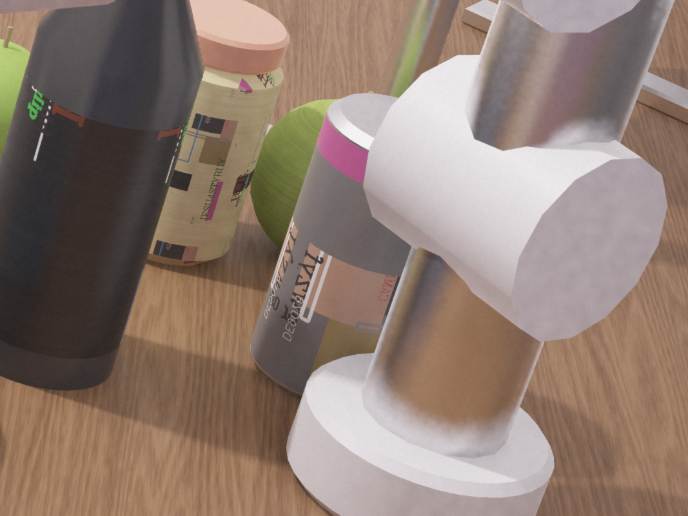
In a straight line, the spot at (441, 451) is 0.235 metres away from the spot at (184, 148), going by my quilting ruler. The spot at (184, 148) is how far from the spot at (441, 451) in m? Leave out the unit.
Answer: 0.235
